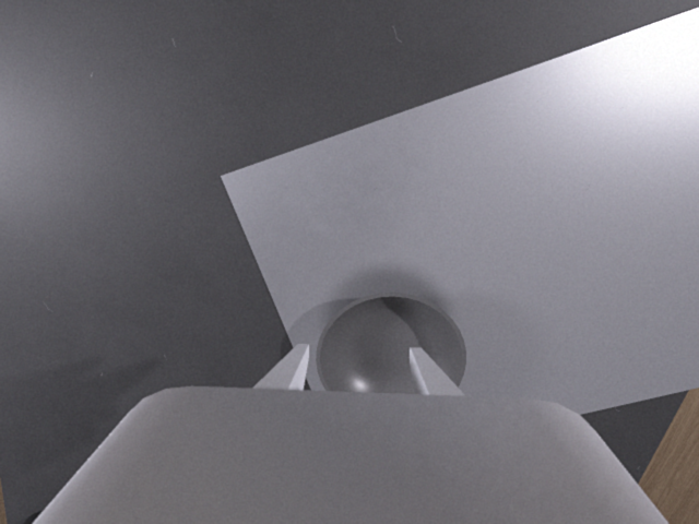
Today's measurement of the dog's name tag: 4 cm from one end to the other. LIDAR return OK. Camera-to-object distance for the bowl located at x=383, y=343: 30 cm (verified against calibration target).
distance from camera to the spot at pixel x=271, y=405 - 7 cm.
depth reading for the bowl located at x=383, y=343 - 30 cm.
